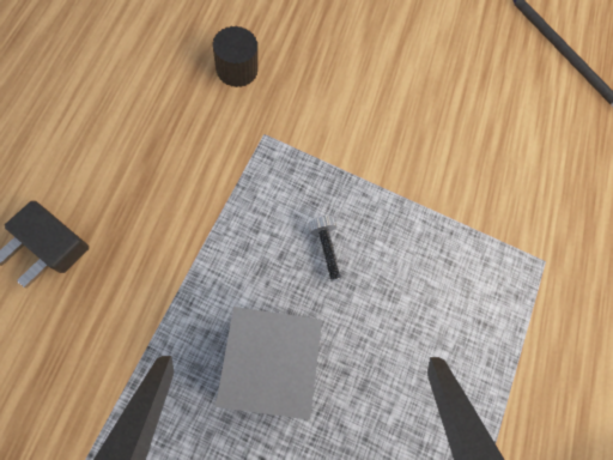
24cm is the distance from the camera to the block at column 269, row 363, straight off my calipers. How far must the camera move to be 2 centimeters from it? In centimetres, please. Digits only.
22
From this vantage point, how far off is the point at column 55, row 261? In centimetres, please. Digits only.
27.9
